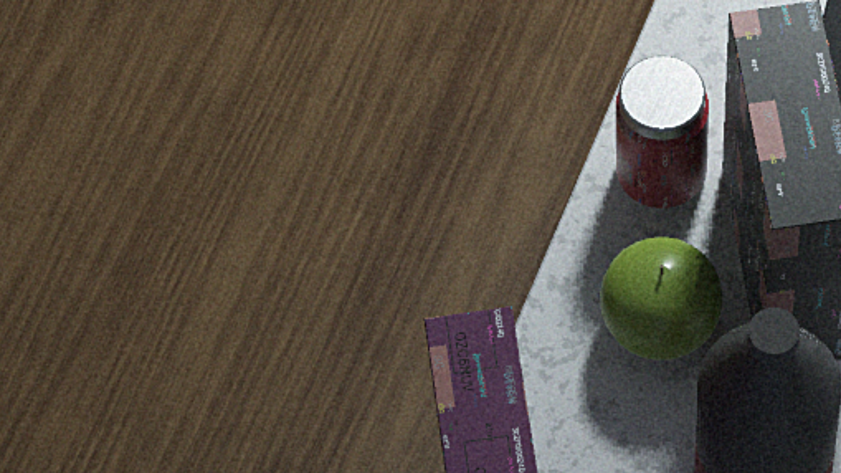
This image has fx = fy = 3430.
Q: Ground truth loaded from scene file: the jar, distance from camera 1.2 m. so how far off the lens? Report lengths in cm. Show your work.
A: Distance = 120.0 cm, as given
There's nothing to calculate: the depth is 120.0 cm.
